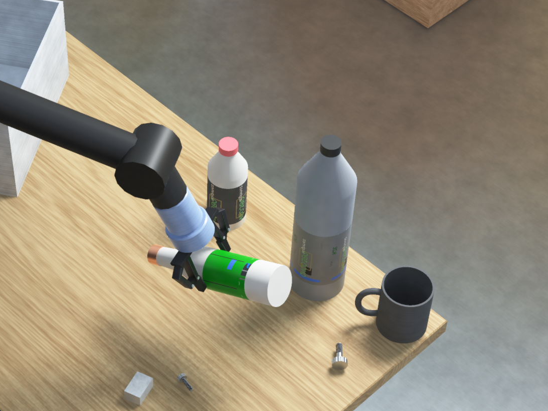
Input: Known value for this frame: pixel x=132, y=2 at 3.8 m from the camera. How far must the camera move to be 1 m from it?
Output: 2.8 m
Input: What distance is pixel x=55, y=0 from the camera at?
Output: 2.45 m
